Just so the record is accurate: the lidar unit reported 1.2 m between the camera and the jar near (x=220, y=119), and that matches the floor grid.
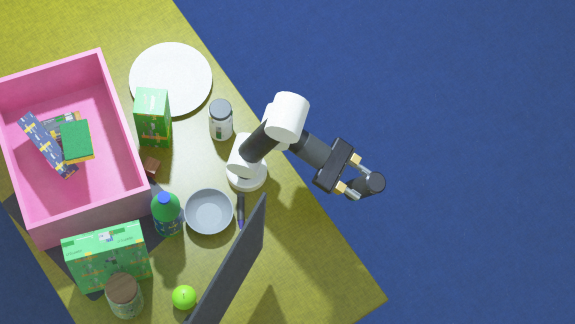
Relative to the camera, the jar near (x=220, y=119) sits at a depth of 1.2 m.
